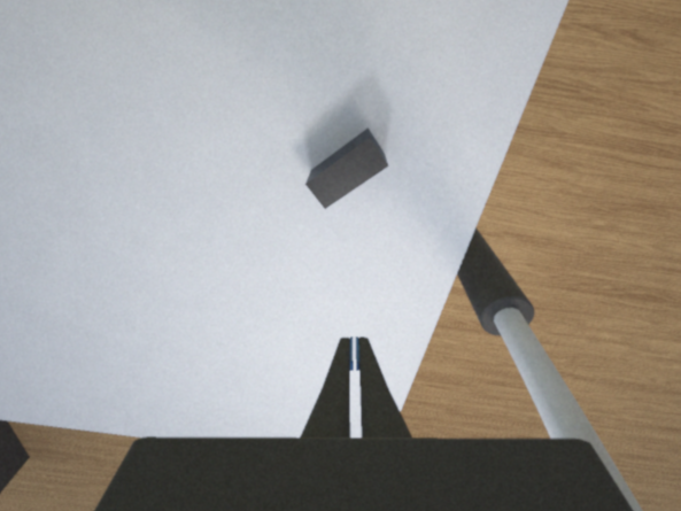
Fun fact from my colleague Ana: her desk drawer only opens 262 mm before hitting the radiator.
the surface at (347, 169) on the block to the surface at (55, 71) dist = 392 mm
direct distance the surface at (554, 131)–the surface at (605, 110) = 174 mm
